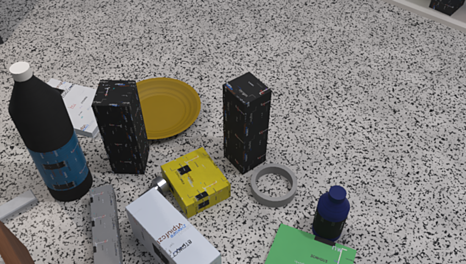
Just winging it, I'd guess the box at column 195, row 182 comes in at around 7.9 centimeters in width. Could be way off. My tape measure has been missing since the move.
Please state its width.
10.3 centimeters
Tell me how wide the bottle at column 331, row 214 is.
5.4 centimeters
